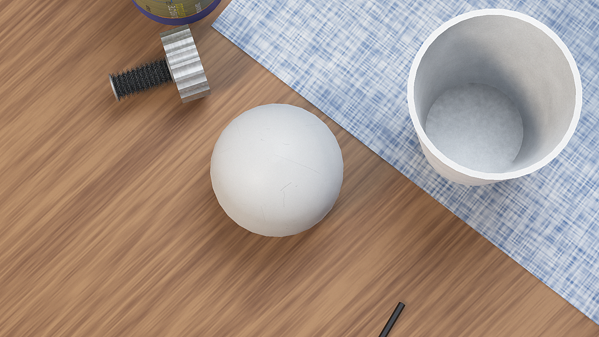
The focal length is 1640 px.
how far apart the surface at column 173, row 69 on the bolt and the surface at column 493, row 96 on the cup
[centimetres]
16.8
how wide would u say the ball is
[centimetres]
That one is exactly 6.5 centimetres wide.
6.5
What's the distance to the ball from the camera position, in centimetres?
78.4
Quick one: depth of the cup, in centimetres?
85.3
